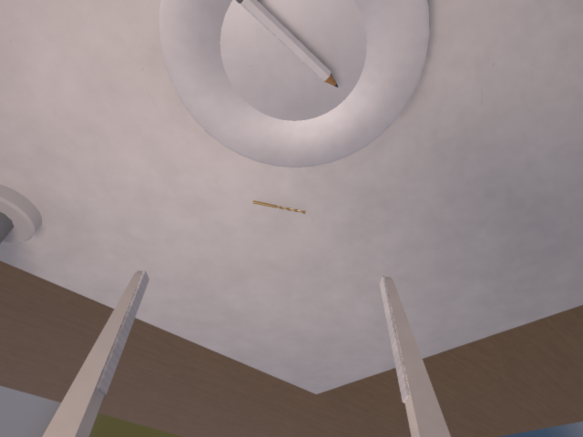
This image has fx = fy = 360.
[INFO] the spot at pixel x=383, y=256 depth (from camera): 48.5 cm.
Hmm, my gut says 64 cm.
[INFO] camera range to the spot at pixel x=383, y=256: 48.5 cm.
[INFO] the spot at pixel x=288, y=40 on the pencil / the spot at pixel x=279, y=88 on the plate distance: 4.8 cm.
